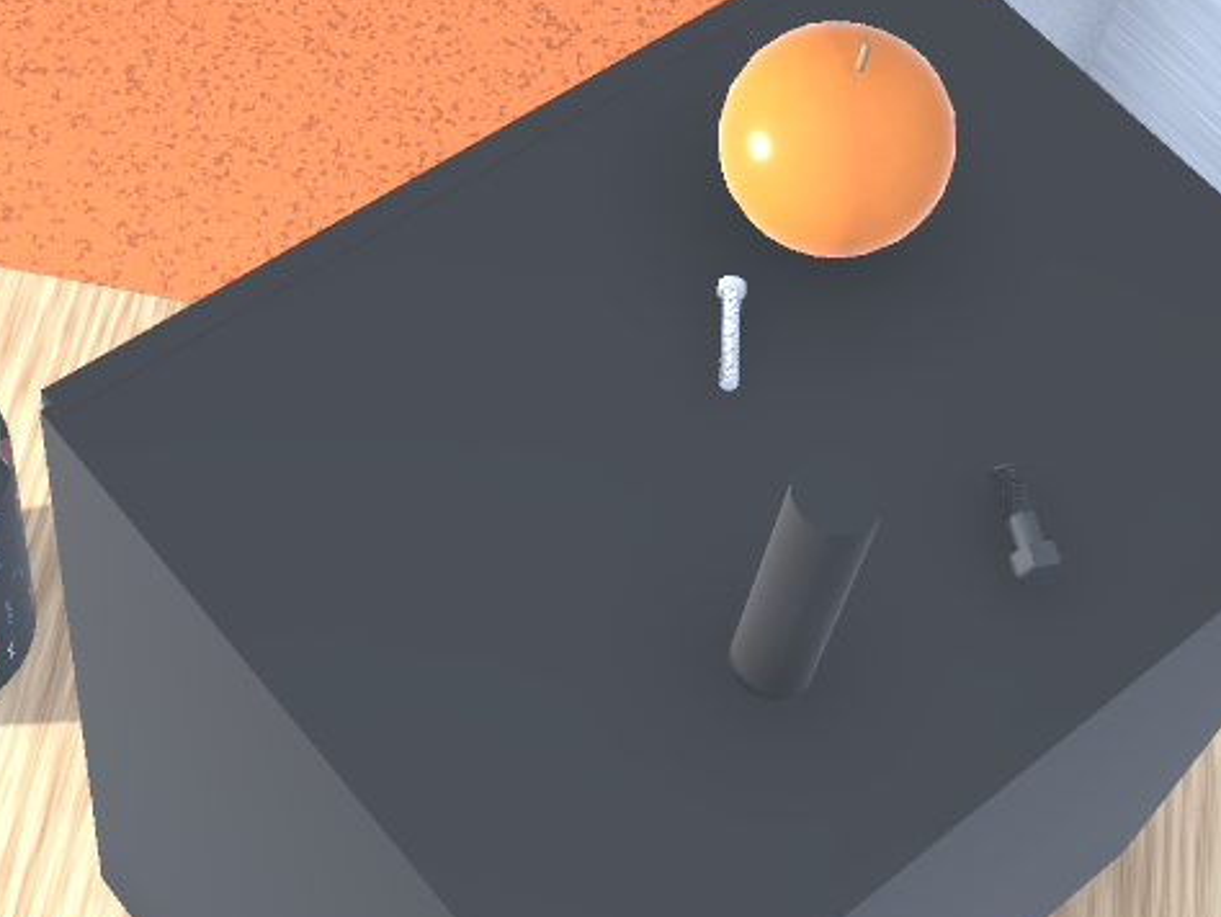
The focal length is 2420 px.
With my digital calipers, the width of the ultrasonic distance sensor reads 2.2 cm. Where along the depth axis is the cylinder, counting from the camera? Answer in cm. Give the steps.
Actual size ~ 2.0 cm
Edges: (764, 560), (846, 591)
Apparent size = sqrt((846 - 764)**2 + (591 - 560)**2) = 88 px
Distance = focal length * actual size / apparent size = 2420 * 2.0 / 88 = 55.0 cm
